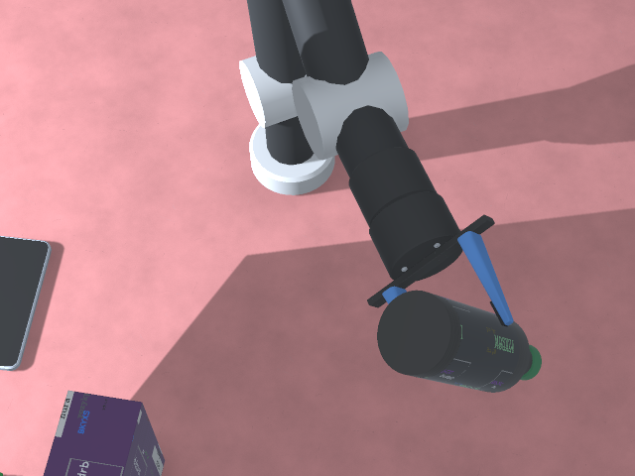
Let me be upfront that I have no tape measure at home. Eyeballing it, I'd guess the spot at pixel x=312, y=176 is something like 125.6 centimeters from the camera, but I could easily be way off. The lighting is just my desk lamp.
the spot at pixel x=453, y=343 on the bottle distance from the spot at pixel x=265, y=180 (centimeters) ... 54.1
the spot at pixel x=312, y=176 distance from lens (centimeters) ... 134.3
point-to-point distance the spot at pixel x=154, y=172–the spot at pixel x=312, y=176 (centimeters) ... 18.4
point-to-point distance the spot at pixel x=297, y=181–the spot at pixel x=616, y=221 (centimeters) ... 35.4
